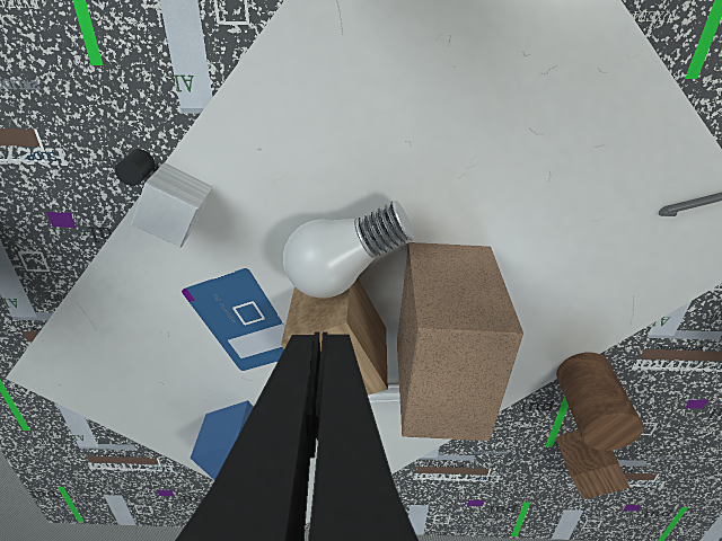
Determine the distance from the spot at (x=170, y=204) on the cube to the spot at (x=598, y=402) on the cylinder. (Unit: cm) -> 29.9
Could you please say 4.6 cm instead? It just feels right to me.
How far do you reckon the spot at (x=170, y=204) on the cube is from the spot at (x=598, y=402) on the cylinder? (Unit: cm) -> 29.9
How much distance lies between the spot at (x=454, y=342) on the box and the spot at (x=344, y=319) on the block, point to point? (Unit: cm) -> 6.6
